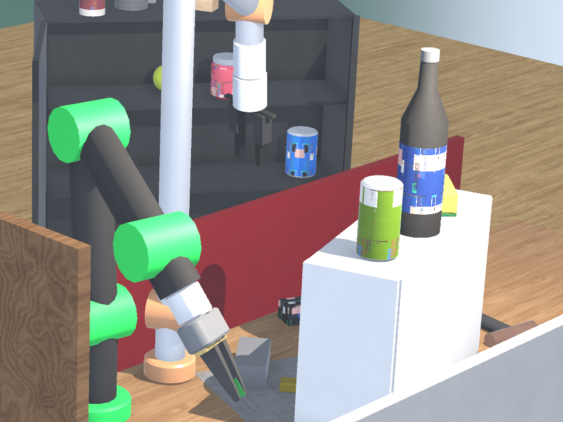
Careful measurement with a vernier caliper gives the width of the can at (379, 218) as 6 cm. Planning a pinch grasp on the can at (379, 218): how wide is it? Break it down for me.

Actual size = 6.0 cm, as given
No estimate is needed, so the answer is 6.0 cm.
